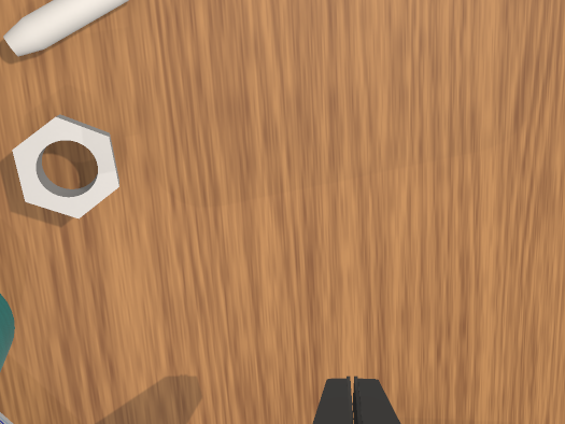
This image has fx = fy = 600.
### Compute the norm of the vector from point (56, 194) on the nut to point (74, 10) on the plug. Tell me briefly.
Straight line: 2 inches.

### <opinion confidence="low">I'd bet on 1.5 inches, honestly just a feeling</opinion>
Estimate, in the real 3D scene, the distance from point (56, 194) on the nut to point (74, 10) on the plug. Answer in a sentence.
They're about 2 inches apart.

